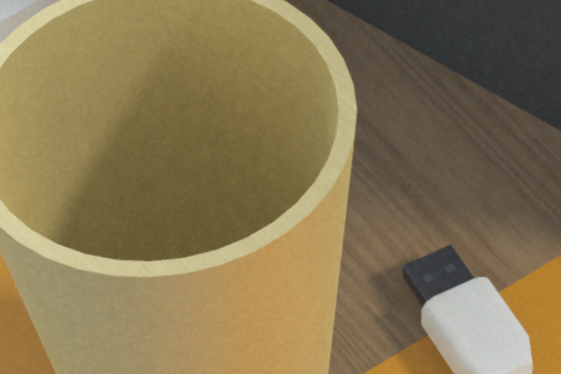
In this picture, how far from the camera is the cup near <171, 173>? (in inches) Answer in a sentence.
It's roughly 14.9 inches from the lens.
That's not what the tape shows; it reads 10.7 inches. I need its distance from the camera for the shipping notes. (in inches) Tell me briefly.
10.7 inches, going by the figure you gave.
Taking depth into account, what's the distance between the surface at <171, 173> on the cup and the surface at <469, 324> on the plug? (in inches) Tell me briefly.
Straight line: 2.1 inches.
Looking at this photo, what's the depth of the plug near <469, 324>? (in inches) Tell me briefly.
11.5 inches.
